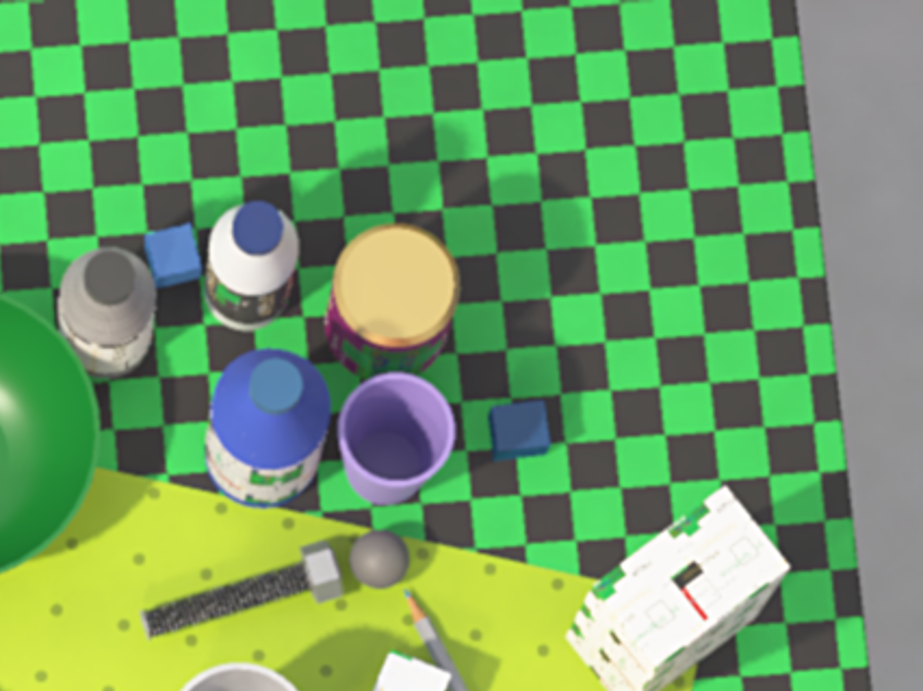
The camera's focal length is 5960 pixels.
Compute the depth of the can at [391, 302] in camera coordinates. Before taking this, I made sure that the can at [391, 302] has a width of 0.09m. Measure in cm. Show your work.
Physical size: about 9.0 cm (your figure)
Edges: (331, 283), (448, 322)
Apparent size = sqrt((448 - 331)^2 + (322 - 283)^2) = 123 px
Distance from the camera = focal length * physical size / apparent size = 5960 * 9.0 / 123 = 436.1 cm
